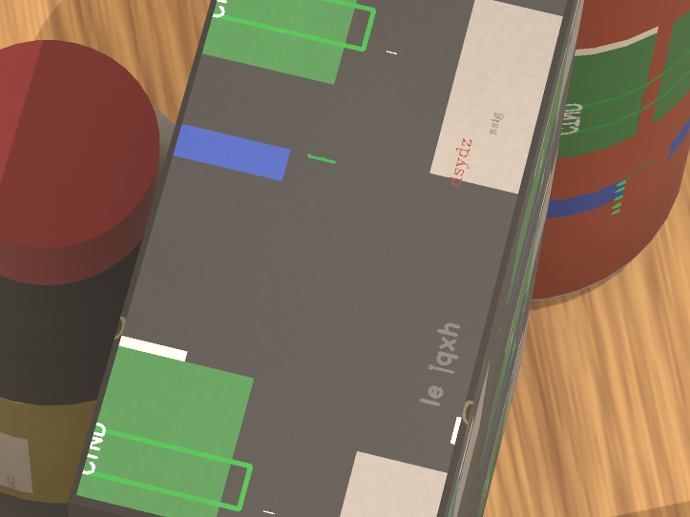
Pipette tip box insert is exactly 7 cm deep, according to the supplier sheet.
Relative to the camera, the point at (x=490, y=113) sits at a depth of 54 cm.
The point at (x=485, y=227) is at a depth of 54 cm.
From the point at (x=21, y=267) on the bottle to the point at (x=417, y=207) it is 10 cm.
